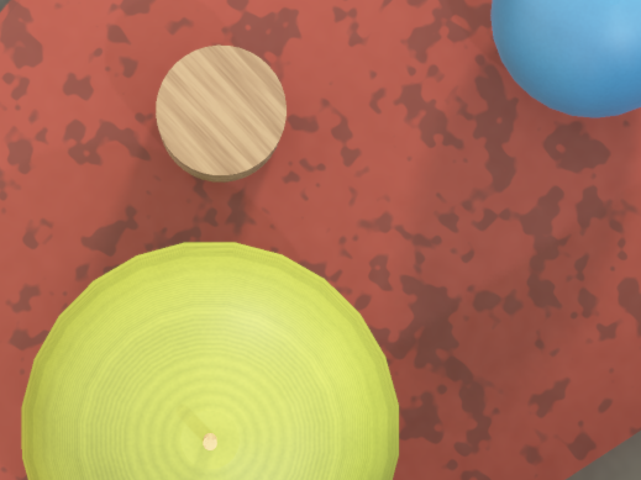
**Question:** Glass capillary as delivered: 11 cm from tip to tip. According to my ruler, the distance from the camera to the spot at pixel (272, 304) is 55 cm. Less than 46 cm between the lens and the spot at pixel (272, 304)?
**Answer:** No

